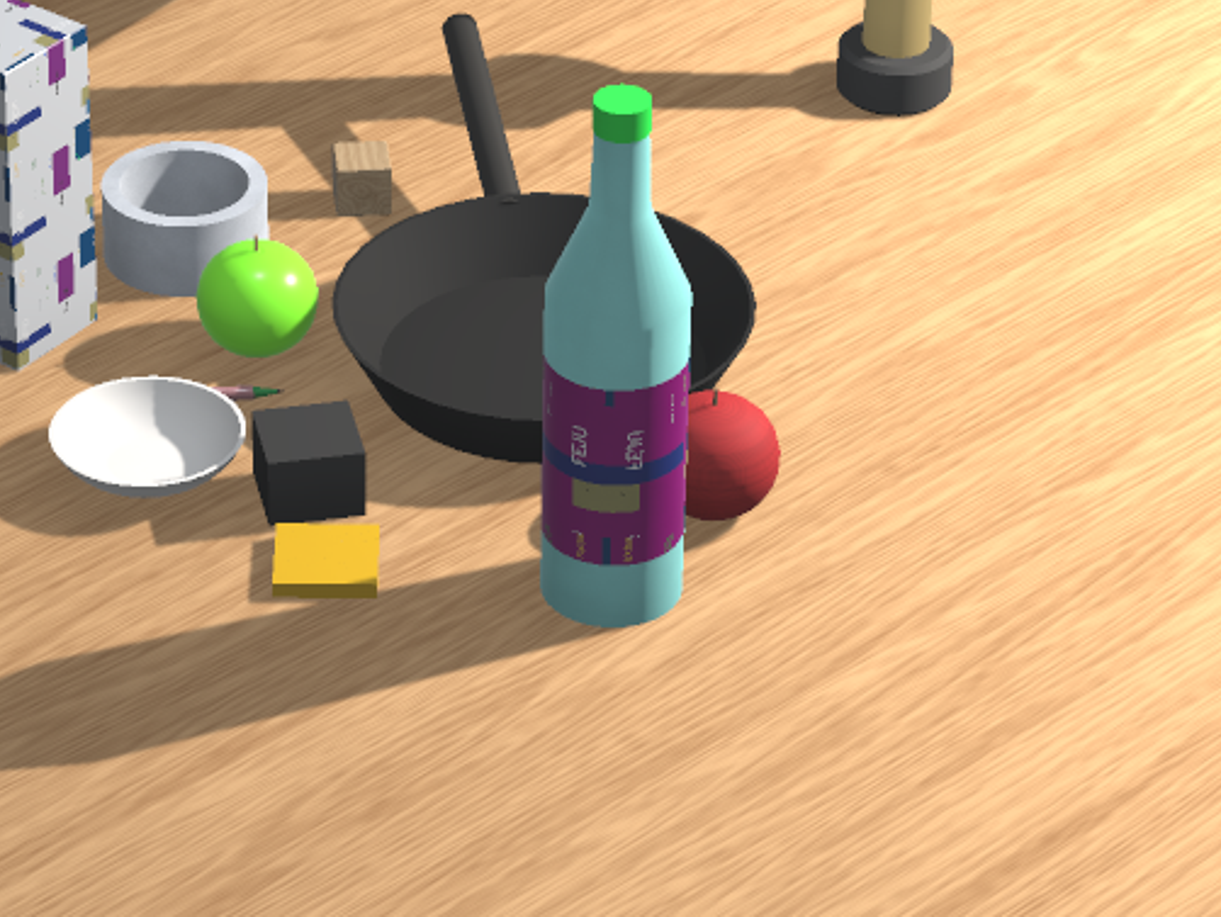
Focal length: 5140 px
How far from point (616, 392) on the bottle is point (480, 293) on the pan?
Around 0.36m.
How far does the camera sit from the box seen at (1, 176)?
The depth is 2.86m.
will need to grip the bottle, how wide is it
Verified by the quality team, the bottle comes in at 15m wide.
About 0.08m, going by the photo. Is 15m a typo?
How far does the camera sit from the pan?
The depth is 2.99m.
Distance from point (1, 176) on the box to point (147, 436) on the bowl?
It's about 0.17m.
